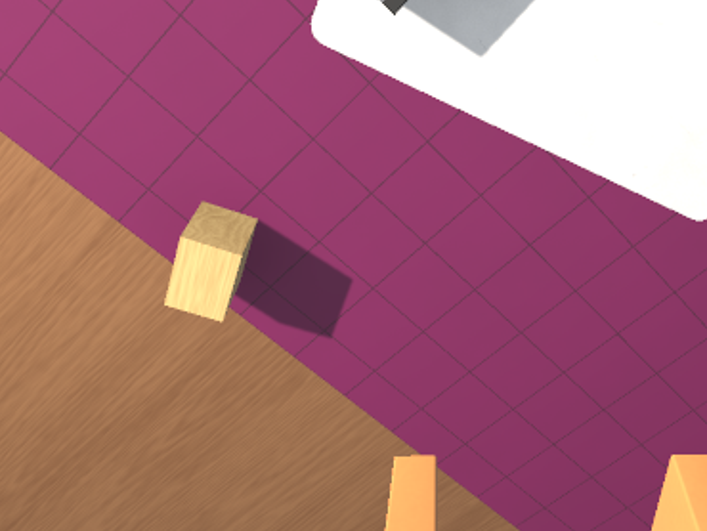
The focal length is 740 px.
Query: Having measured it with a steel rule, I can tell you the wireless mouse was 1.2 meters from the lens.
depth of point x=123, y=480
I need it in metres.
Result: 1.835 meters
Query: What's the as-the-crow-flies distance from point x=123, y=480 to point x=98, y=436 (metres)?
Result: 0.14 meters
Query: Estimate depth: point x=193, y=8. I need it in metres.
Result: 0.383 meters
